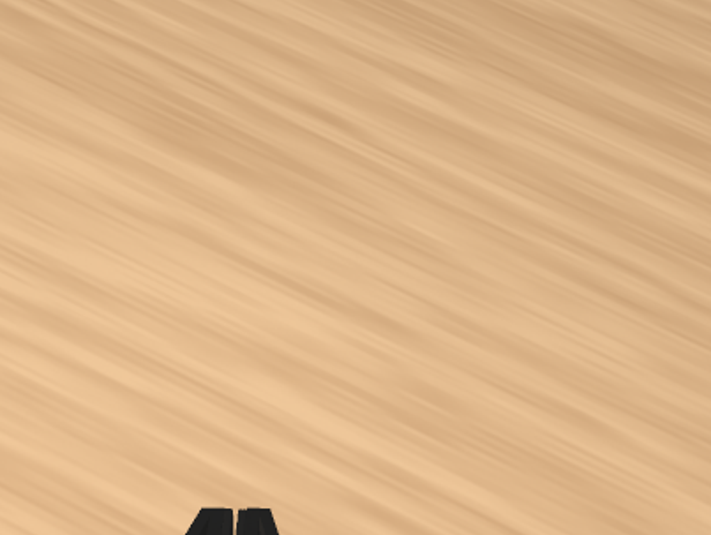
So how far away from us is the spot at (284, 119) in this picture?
18.8 cm
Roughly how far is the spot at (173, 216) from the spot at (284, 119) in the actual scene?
3.5 cm
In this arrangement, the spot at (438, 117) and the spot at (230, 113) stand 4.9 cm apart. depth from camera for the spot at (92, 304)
16.8 cm
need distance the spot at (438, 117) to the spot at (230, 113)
4.9 cm
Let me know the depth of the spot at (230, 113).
18.5 cm
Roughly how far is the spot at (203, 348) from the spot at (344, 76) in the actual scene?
7.3 cm
